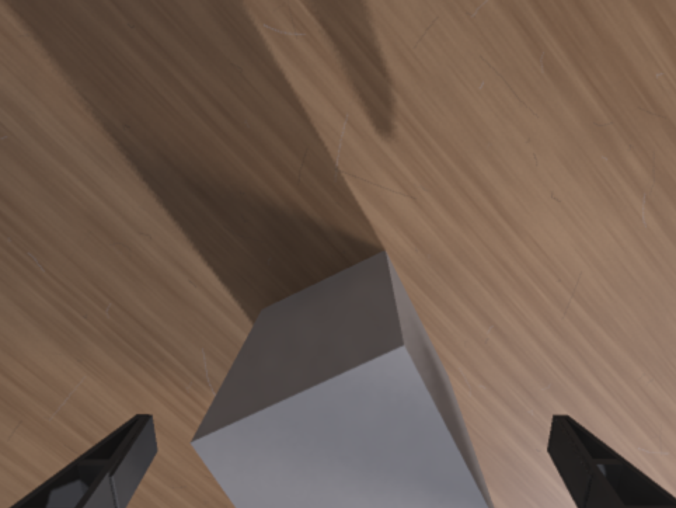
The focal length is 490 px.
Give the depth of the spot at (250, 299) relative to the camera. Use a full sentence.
Seen from the camera, the spot at (250, 299) lies at a depth of 155 mm.

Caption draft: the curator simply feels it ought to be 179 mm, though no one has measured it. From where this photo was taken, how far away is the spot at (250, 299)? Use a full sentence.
Measured from the camera, the spot at (250, 299) is 155 mm away.

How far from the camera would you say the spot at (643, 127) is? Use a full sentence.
Seen from the camera, the spot at (643, 127) lies at a depth of 136 mm.

